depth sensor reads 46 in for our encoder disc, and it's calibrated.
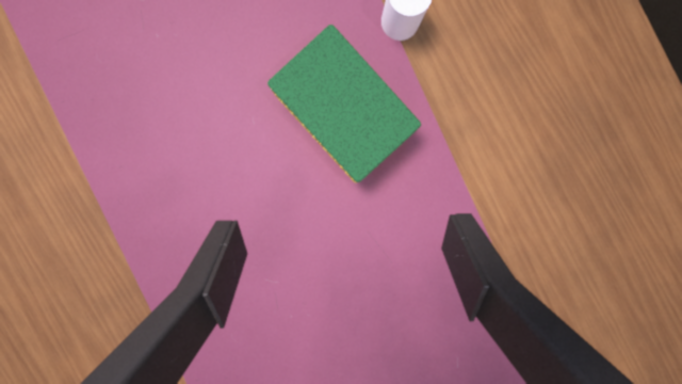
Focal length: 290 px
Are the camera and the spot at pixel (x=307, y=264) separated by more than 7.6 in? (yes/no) Yes
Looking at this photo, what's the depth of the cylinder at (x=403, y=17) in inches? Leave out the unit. 8.1
